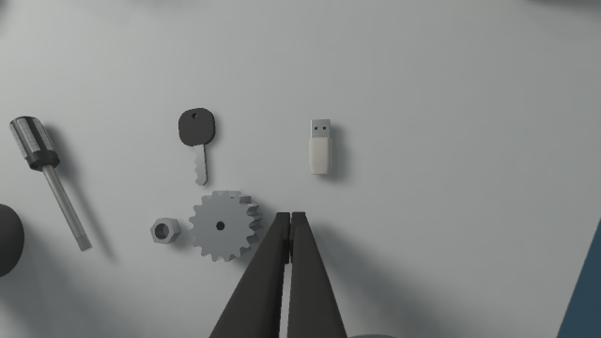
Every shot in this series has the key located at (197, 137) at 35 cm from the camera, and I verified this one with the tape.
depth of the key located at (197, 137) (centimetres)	35
